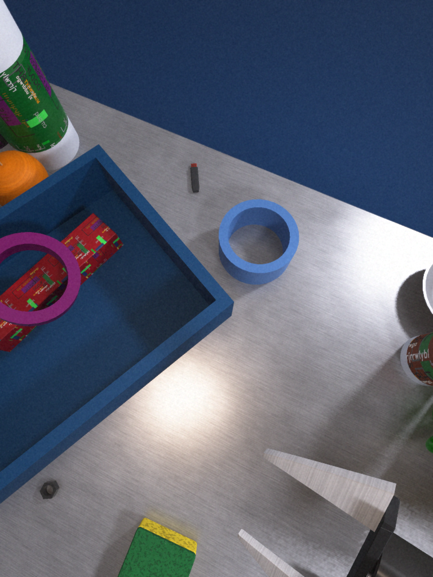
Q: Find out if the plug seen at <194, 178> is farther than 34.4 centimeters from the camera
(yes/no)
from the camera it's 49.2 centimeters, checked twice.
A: yes
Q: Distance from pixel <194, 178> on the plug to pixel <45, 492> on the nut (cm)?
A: 43 centimeters
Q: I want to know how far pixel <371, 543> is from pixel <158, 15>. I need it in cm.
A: 235.1 centimeters
